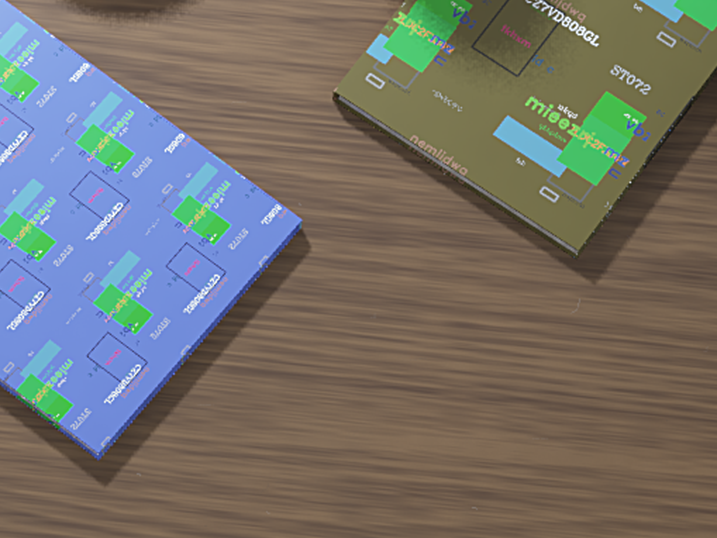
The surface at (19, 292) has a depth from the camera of 2.4 metres.
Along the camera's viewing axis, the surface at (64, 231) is 2.4 metres out.
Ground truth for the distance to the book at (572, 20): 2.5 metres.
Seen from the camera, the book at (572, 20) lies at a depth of 2.5 metres.
